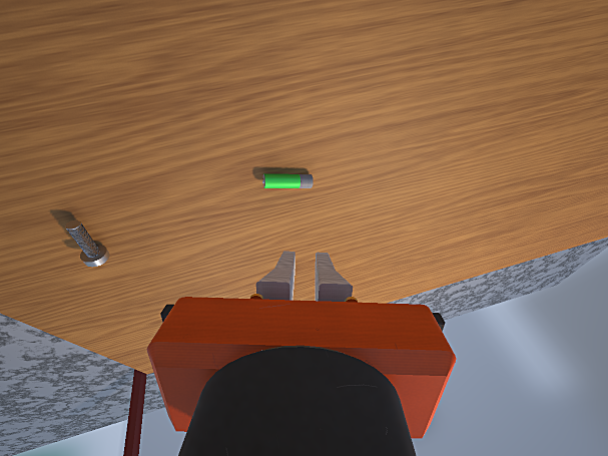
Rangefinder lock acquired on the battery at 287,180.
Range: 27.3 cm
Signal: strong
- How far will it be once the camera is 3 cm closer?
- 24.3 cm
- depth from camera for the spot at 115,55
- Approximately 17.7 cm
